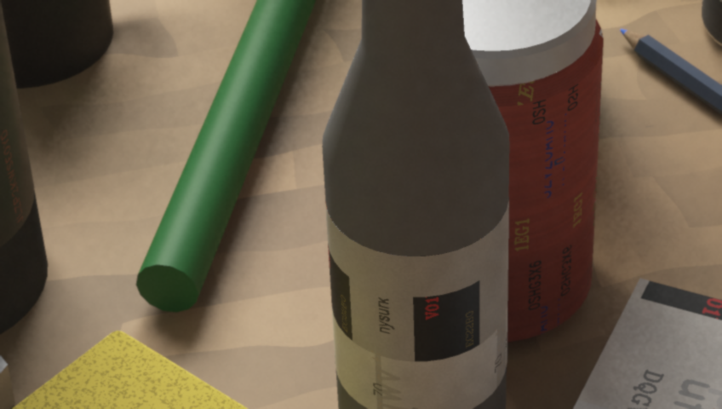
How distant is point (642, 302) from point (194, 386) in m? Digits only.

0.167

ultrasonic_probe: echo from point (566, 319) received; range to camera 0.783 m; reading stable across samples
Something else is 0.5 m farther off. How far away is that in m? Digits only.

1.283

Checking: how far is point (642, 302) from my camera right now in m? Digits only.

0.753

